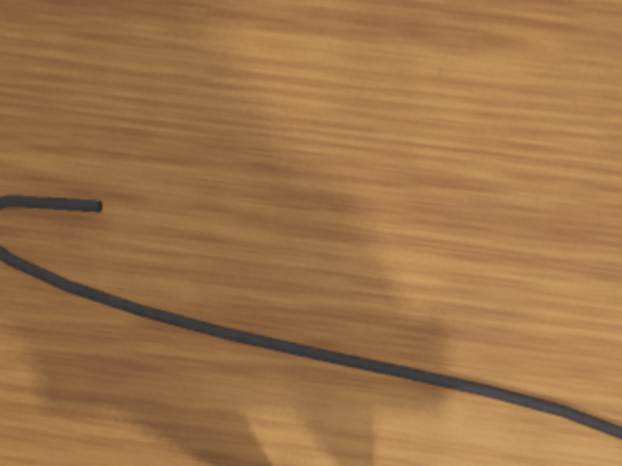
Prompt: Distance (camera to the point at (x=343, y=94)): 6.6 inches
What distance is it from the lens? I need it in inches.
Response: 6.6 inches.

